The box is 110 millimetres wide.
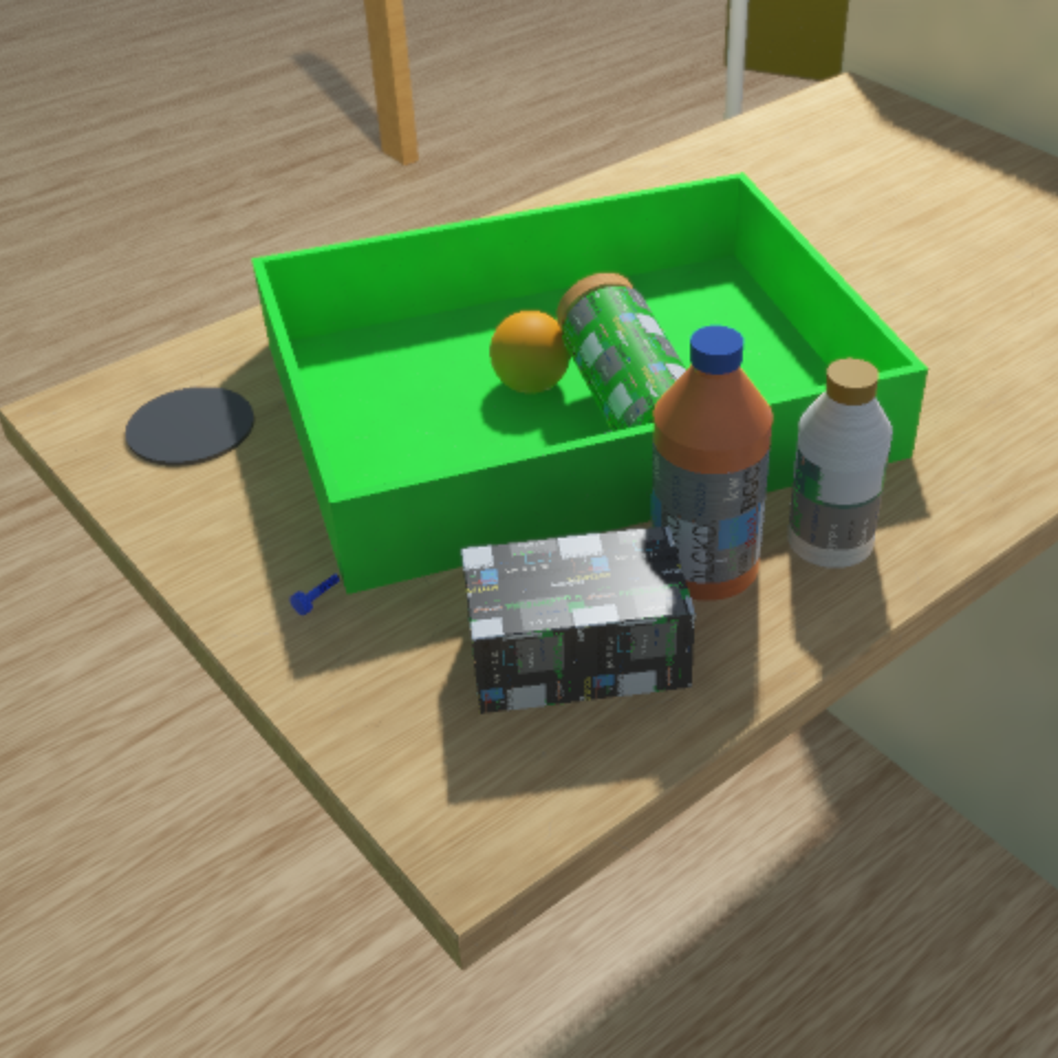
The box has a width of 110 millimetres.
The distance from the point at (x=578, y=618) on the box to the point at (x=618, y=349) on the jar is 209 millimetres.
